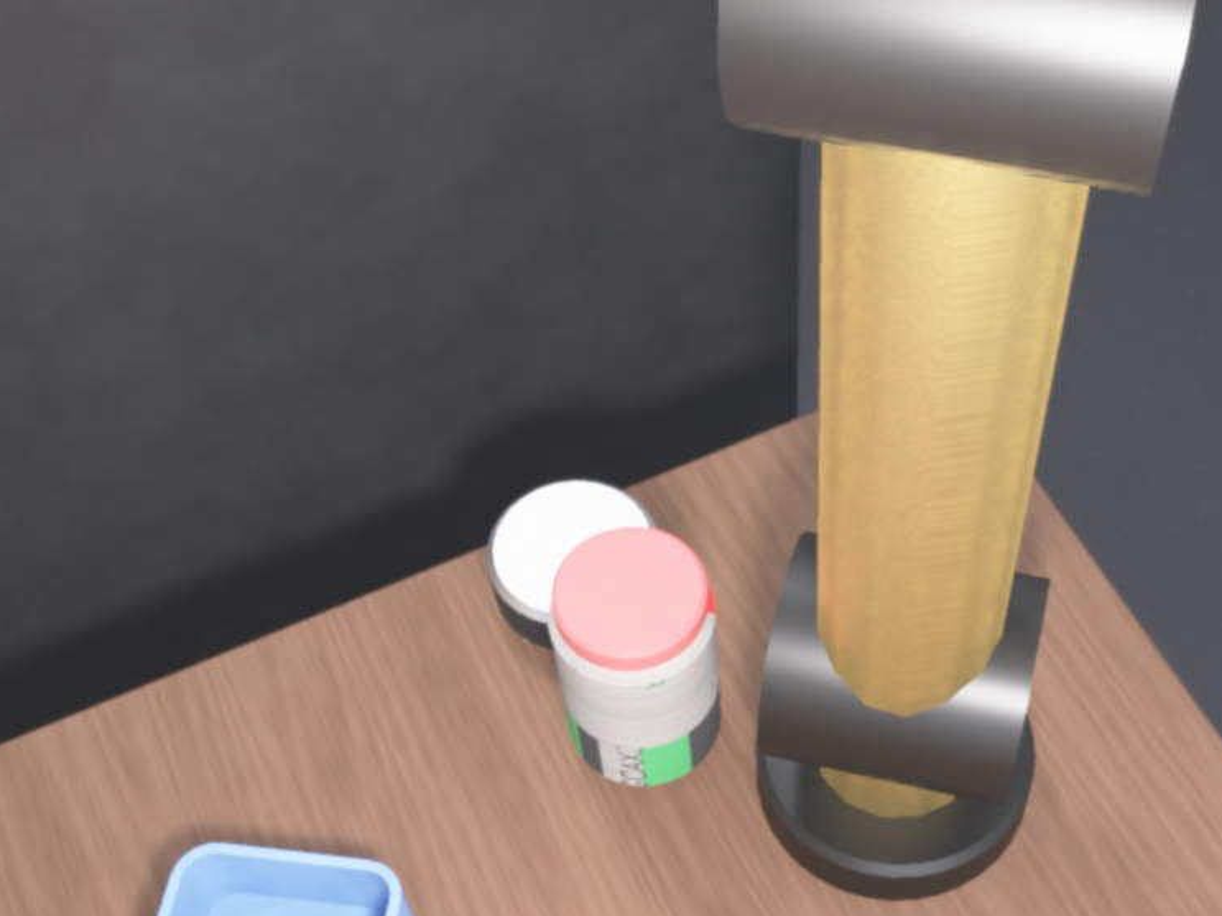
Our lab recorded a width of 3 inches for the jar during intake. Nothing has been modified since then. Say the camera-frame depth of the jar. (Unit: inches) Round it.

Approximately 34 inches

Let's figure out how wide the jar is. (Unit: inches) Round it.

3 inches

